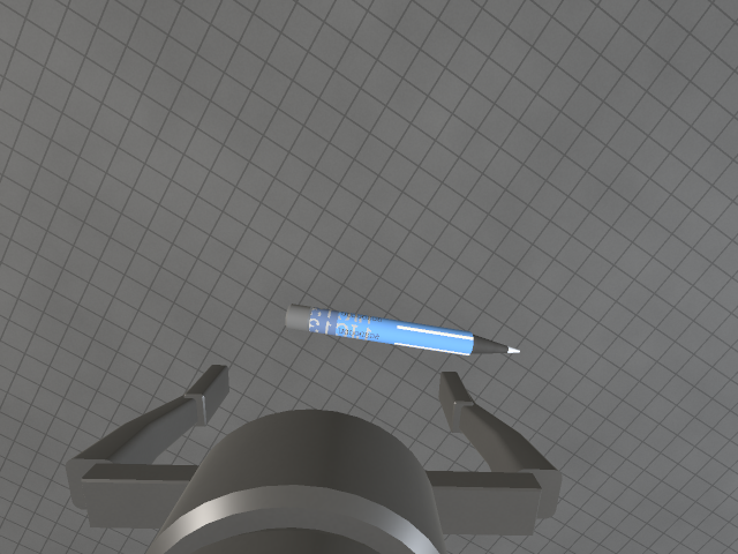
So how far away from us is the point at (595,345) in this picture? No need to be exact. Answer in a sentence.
The distance from the camera to the point at (595,345) is 6 inches.
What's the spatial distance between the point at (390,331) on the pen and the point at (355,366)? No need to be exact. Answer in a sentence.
A straight line from the point at (390,331) on the pen to the point at (355,366) would be 1 inch long.
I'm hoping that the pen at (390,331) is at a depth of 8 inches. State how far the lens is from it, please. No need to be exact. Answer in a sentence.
The camera is separated from the pen at (390,331) by 6 inches.
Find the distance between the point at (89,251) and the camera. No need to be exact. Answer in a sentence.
The depth of the point at (89,251) is 6 inches.
